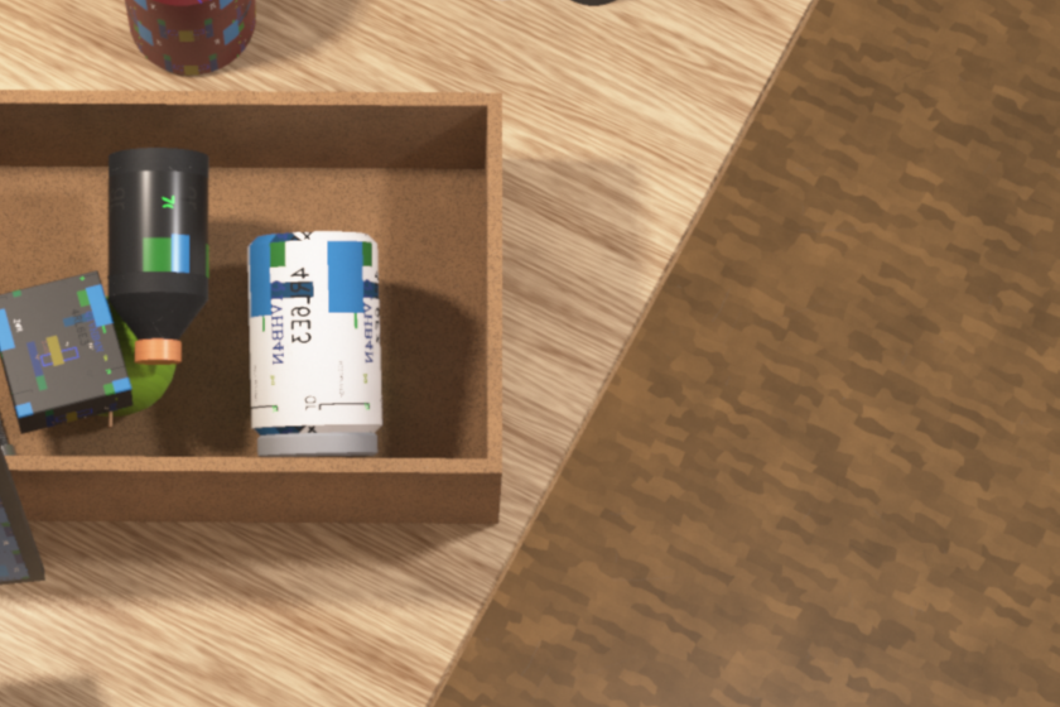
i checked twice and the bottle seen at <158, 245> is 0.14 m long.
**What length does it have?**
0.14 m.

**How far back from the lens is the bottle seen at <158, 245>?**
2.51 m.

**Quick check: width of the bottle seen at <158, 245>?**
0.06 m.

